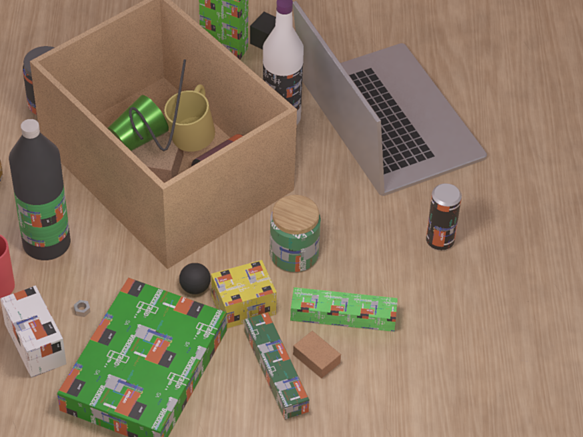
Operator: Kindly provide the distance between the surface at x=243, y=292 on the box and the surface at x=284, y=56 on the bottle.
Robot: Roughly 0.48 m.
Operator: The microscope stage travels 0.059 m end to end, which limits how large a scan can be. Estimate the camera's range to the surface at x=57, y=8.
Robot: I'd say 3.39 m.
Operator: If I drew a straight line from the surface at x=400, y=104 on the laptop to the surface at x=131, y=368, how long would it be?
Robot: The distance is about 0.83 m.
